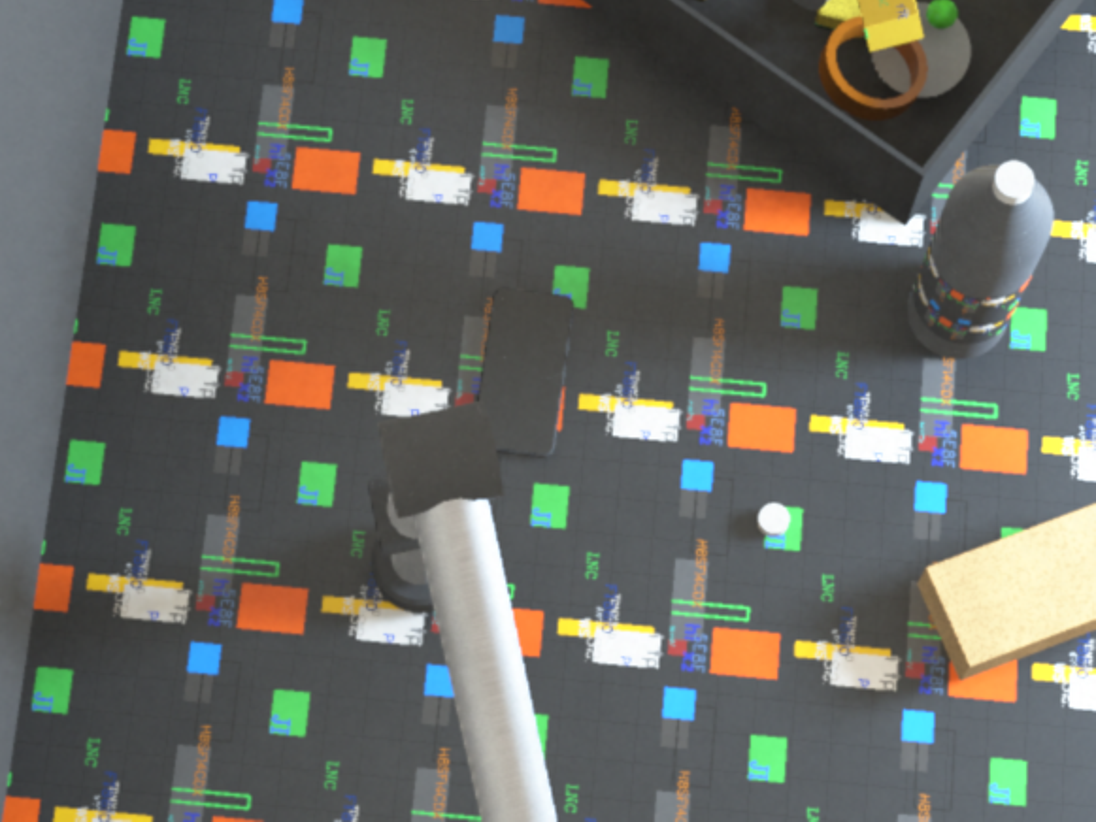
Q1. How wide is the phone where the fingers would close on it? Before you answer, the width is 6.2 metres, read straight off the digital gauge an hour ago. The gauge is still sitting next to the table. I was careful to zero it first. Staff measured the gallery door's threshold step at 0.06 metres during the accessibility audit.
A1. Roughly 0.07 metres. The 6.2 metres figure must have the wrong number or unit.

